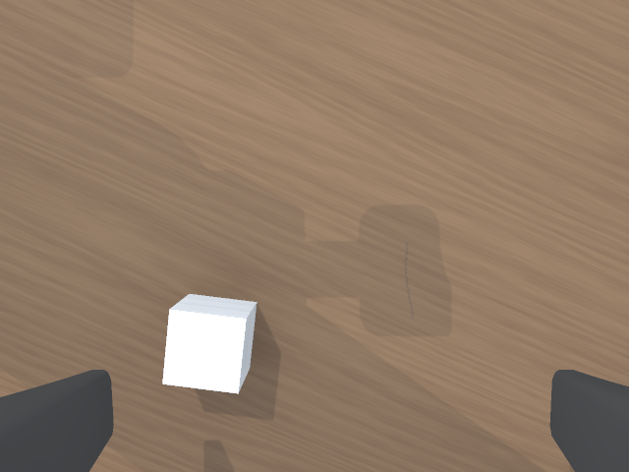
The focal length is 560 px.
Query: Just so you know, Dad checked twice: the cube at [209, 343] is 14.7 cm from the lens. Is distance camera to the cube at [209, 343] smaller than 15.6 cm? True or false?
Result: True.
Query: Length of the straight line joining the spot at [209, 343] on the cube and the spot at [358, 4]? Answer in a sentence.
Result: Taking depth into account, the spot at [209, 343] on the cube and the spot at [358, 4] are 10.2 cm apart.
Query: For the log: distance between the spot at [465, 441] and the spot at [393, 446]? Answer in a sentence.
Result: The spot at [465, 441] and the spot at [393, 446] are 2.2 cm apart.
